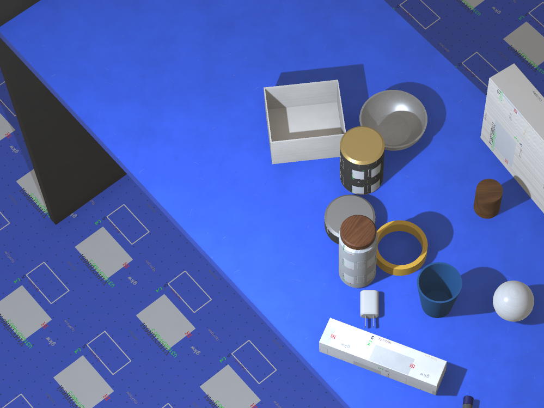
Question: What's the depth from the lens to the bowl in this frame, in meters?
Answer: 2.86 m.

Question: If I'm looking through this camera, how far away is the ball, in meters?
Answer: 2.63 m.

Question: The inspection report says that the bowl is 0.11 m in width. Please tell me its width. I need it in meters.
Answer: 0.11 m.

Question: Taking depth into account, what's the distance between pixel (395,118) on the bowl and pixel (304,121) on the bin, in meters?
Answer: 0.16 m.

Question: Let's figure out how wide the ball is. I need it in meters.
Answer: 0.06 m.

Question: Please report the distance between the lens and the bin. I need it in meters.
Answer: 2.81 m.

